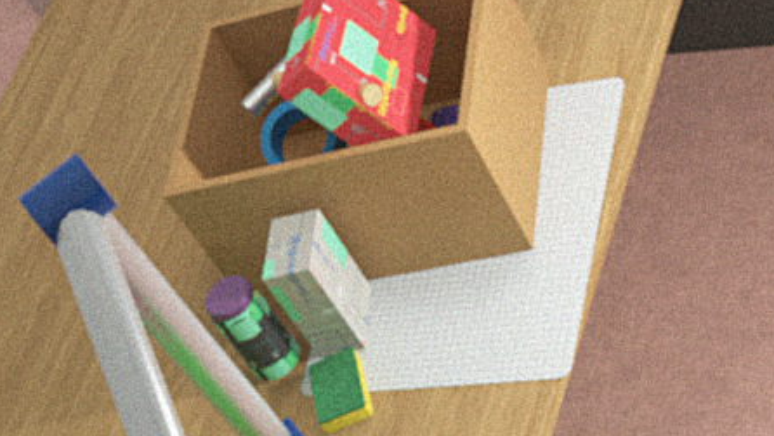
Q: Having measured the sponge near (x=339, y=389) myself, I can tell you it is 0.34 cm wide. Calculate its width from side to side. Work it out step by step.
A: 0.34 cm can't be right, so I'll go by the picture.
Depth ≈ 219.6 cm
Edges: (312, 396), (365, 385)
Size in the image = √((365 − 312)² + (396 − 385)²) = 54 px
Focal length ≈ 1830 px
True size = depth × size in the image / focal length = 219.6 × 54 / 1830 = 6.5 cm
